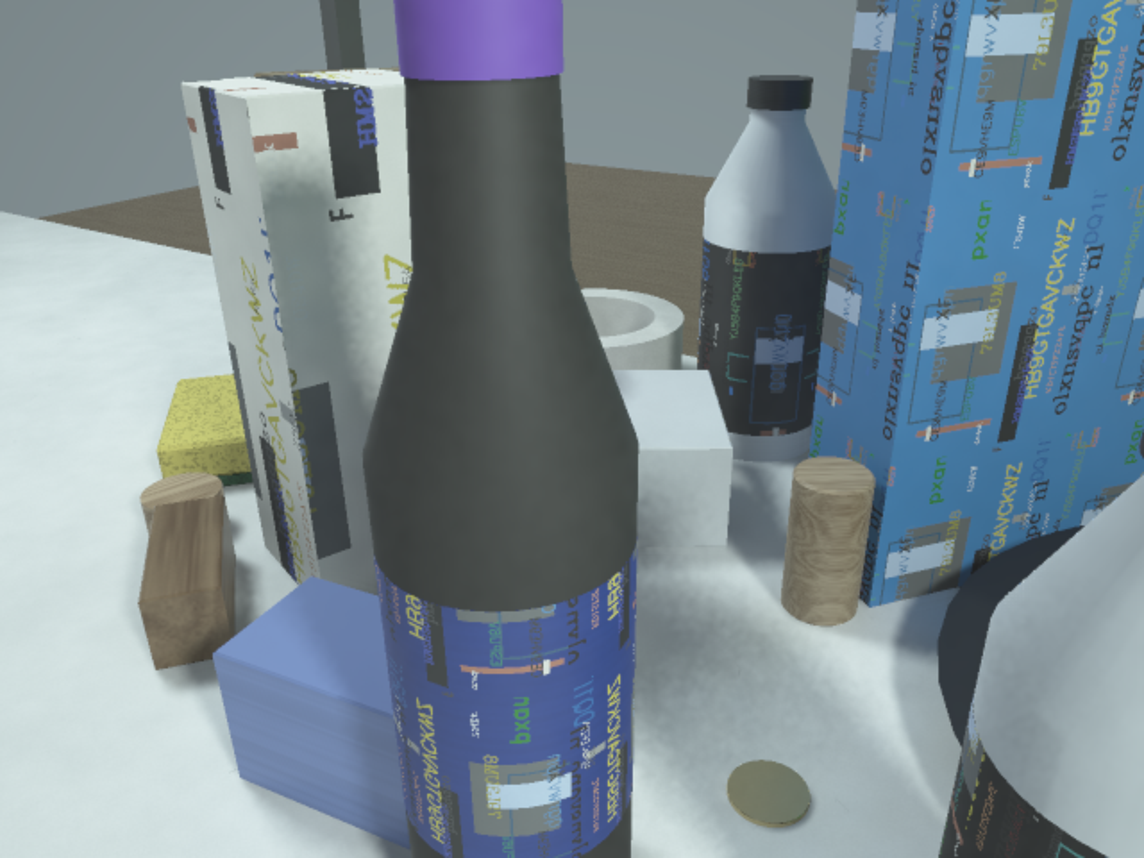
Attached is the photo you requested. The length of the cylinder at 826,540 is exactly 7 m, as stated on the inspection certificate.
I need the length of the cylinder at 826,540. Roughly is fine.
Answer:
That 7 m doesn't fit this picture. I'd estimate 7 cm.
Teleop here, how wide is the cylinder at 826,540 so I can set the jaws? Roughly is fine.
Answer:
It's about 3 cm across.
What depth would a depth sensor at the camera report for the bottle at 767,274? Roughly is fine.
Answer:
45 cm or so.
